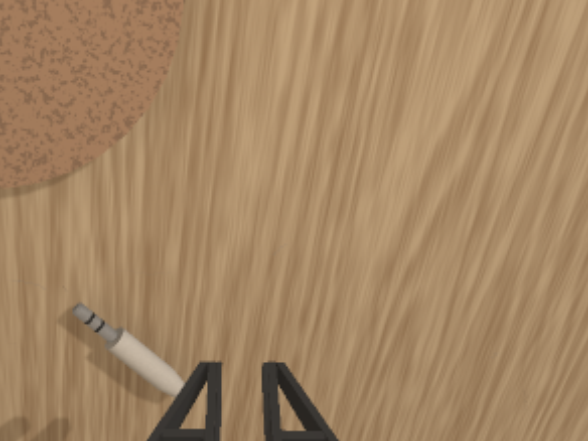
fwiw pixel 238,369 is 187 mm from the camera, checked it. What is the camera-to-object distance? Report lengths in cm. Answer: 18.7 cm
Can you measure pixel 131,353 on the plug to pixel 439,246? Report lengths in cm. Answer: 8.5 cm
